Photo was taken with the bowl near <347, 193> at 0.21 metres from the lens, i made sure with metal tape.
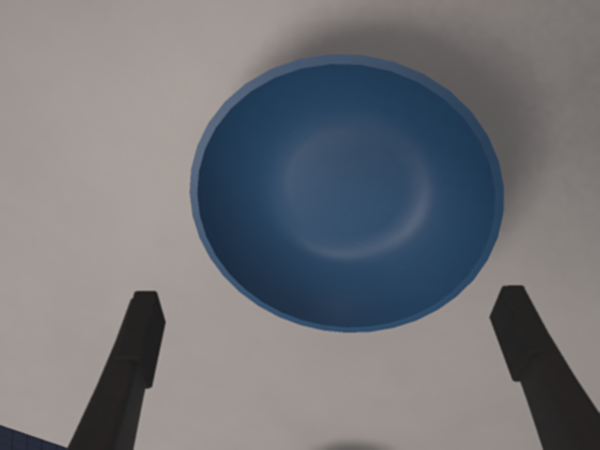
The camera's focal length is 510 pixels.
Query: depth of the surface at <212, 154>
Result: 0.189 metres
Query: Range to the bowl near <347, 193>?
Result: 0.21 metres
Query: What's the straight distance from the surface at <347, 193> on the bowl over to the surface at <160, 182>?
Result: 0.083 metres
